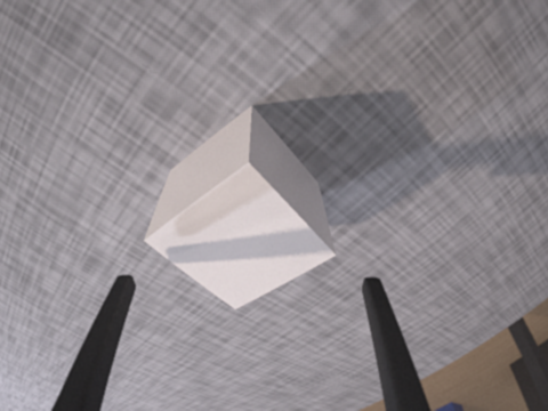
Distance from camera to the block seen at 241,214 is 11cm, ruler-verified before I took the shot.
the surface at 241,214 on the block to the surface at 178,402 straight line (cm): 27.1
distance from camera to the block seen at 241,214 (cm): 11
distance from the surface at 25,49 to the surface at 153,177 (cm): 8.2
